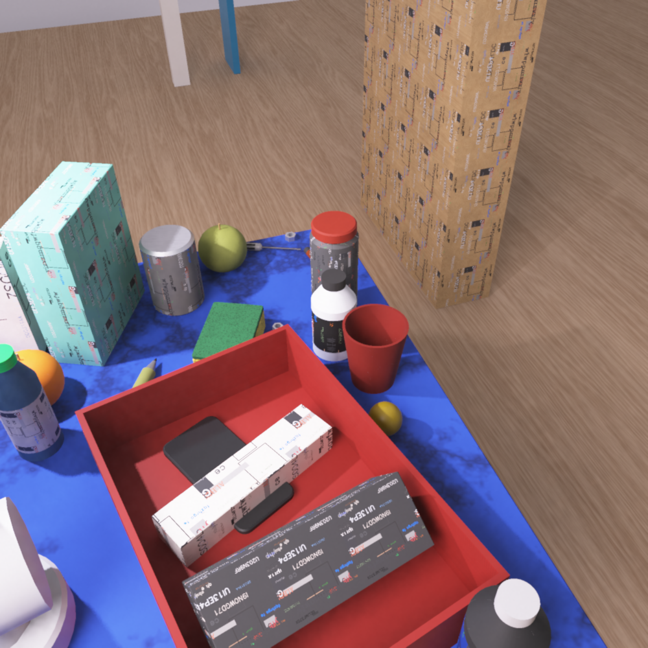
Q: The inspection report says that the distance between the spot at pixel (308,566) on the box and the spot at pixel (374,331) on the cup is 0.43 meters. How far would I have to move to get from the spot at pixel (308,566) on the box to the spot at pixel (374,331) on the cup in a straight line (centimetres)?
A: 43
